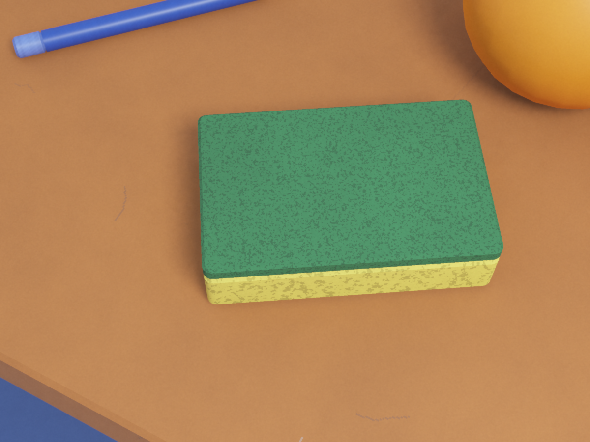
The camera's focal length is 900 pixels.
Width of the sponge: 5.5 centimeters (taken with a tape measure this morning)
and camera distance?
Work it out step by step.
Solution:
Actual size: about 5.5 cm, as given
Opposite edges: (342, 106), (355, 294)
Apparent size = sqrt((355 - 342)^2 + (294 - 106)^2) = 188 px
Distance = focal length * actual size / apparent size = 900 * 5.5 / 188 = 26.3 cm
